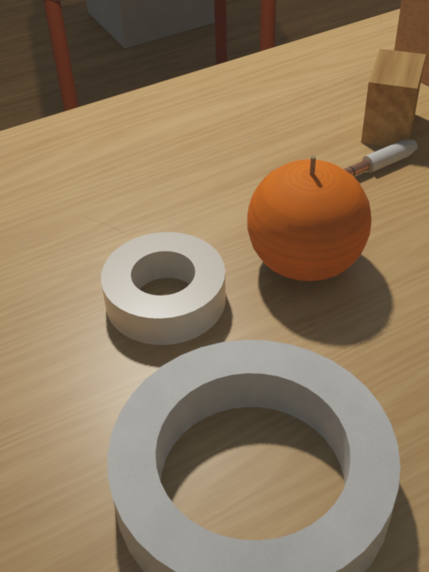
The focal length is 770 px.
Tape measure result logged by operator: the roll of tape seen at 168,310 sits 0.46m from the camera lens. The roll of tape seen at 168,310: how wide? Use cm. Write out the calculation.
Distance from the camera = 46.0 cm, as given
Edge pixels: (103, 294), (225, 282)
Apparent size = sqrt((225 - 103)**2 + (294 - 282)**2) = 123 px
True size = distance from the camera * apparent size / focal length = 46.0 * 123 / 770 = 7.3 cm
